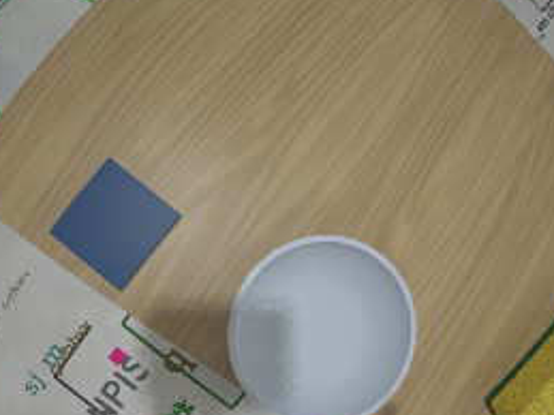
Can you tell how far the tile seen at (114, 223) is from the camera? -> The camera is 20.6 centimeters from the tile seen at (114, 223).
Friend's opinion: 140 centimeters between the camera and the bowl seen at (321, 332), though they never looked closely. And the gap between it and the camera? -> Around 21.8 centimeters.
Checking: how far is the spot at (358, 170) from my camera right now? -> Approximately 23.8 centimeters.
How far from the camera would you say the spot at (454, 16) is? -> The spot at (454, 16) sits about 26.7 centimeters away.
